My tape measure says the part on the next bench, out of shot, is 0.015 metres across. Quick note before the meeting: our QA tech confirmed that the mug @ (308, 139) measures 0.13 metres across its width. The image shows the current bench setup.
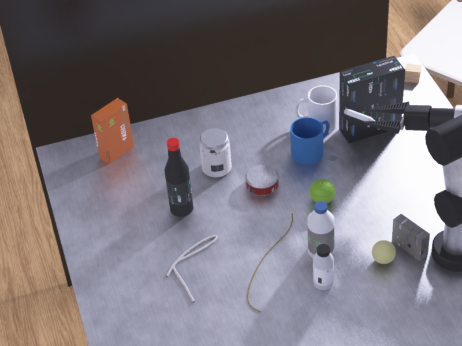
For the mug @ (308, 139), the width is 0.13 metres.
